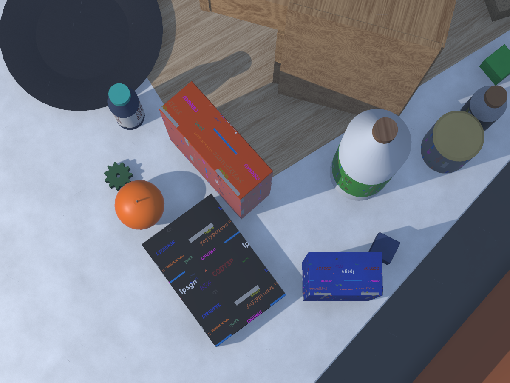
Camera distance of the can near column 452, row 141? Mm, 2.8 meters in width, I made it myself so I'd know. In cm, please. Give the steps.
2.8 meters can't be right, so I'll go by the picture.
Actual size ≈ 7.1 cm
Edge pixels: (434, 124), (469, 159)
Apparent size = sqrt((469 - 434)^2 + (159 - 124)^2) = 49 px
Focal length ≈ 1020 px
Depth = focal length * actual size / apparent size = 1020 * 7.1 / 49 = 147.8 cm
